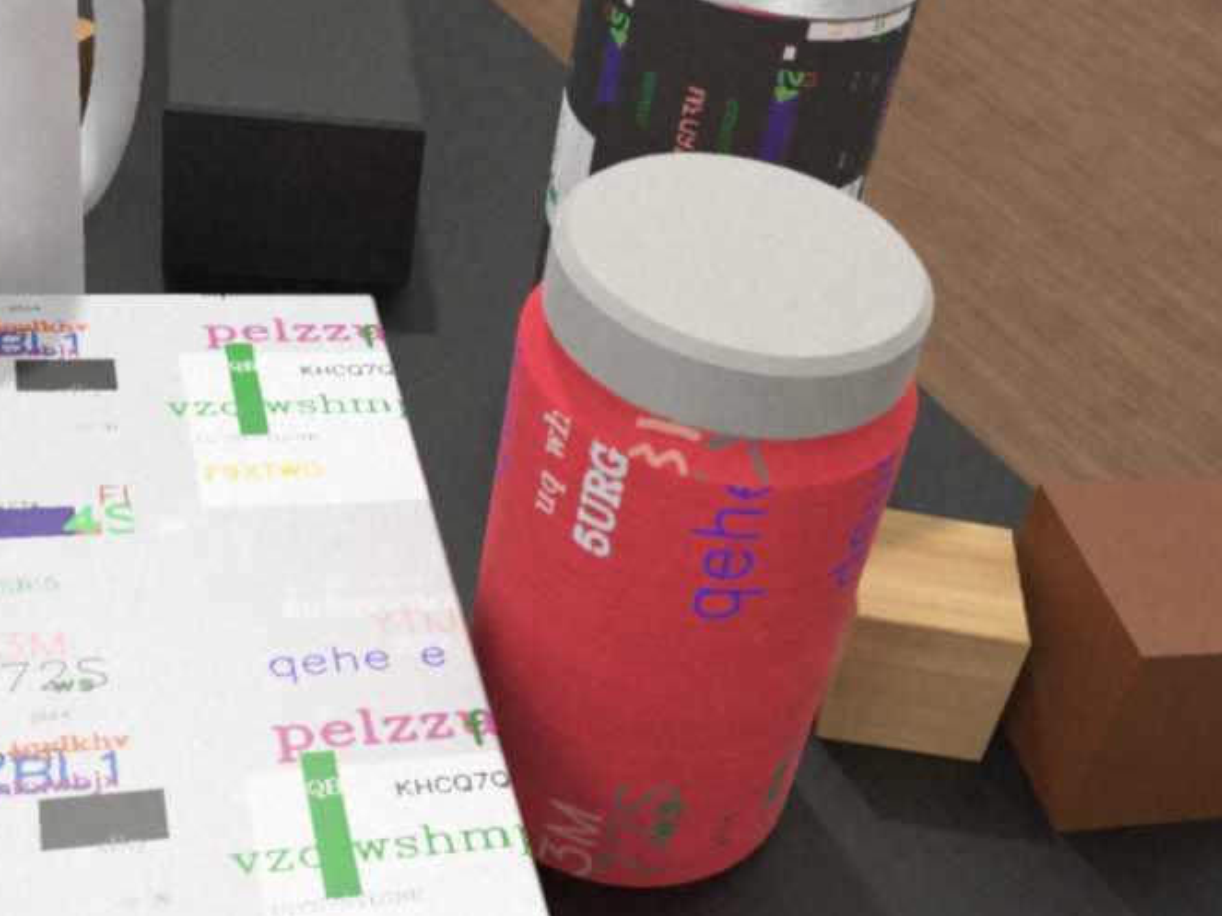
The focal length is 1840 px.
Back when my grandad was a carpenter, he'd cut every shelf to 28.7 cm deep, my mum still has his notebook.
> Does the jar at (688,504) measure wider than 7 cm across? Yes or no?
No
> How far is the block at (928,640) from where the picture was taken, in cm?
Maybe 34.9 cm.
